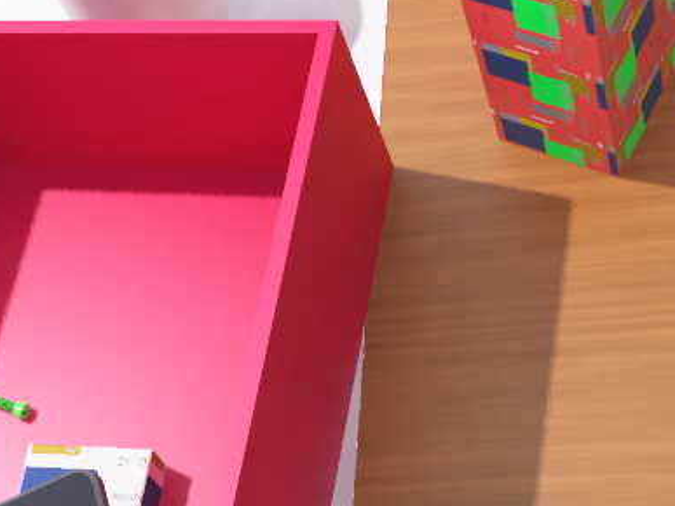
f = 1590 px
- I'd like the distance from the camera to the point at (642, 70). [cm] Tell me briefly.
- Approximately 73.4 cm.
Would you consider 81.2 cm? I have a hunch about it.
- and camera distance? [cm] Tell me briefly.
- 73.4 cm from the camera.
